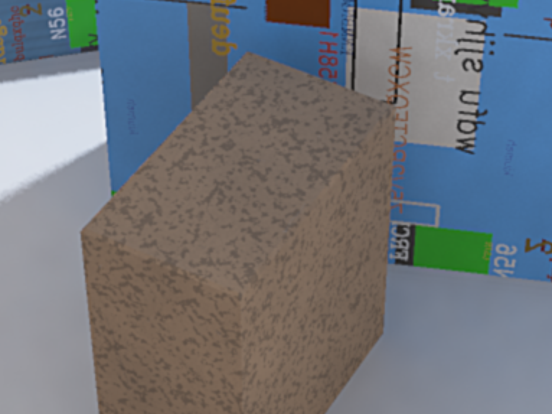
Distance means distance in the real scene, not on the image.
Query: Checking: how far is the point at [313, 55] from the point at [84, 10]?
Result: Around 0.123 m, point to point.
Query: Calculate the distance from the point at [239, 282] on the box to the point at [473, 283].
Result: I'd say 0.127 m.
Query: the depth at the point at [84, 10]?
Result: Close to 0.576 m.
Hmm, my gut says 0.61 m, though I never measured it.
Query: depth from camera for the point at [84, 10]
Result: It's roughly 0.576 m from the lens.
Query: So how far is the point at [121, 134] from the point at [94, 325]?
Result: roughly 0.081 m
